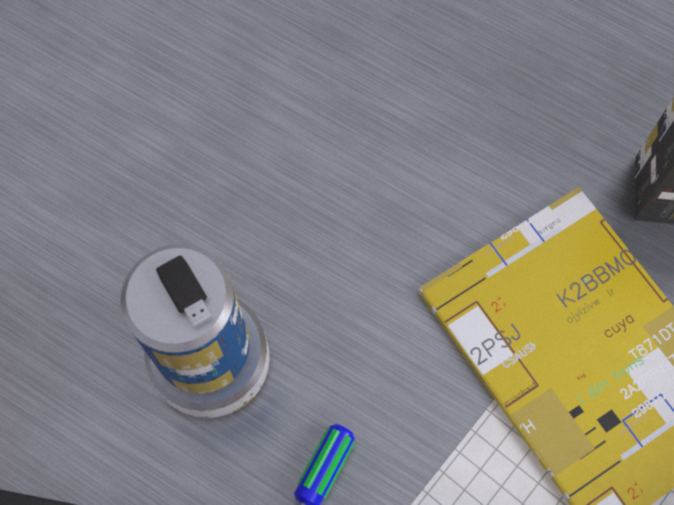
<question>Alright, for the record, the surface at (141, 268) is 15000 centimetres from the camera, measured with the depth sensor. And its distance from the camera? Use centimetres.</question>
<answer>It looks closer to 61.3 centimetres, so I'd double-check that 15000 centimetres.</answer>
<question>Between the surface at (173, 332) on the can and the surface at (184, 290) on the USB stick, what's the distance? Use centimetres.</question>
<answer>2.5 centimetres.</answer>
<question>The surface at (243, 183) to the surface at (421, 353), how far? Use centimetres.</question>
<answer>18.8 centimetres.</answer>
